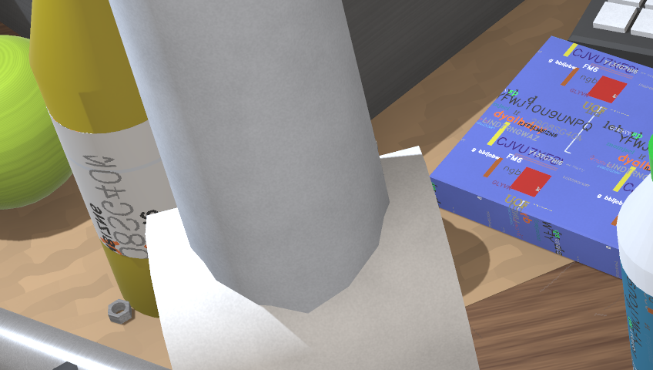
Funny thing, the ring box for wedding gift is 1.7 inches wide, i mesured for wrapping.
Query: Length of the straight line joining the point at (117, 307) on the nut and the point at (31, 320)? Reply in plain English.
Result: Approximately 1.7 inches.
